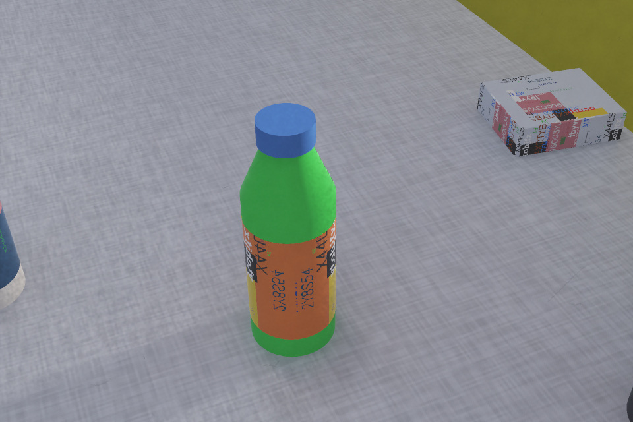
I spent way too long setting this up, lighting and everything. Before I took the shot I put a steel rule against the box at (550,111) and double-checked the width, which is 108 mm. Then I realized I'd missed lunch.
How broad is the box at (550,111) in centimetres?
10.8 cm.
